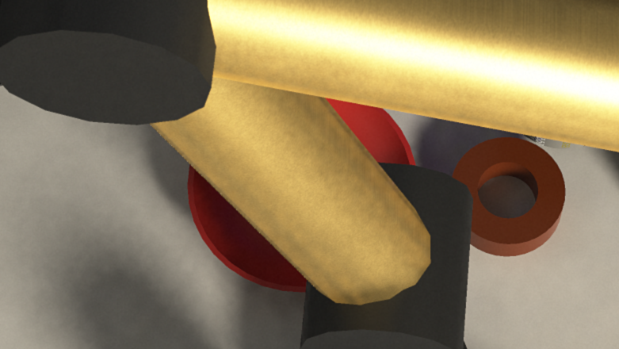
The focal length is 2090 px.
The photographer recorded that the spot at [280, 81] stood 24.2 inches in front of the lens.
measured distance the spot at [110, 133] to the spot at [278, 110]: 15.3 inches
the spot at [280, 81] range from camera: 24.2 inches
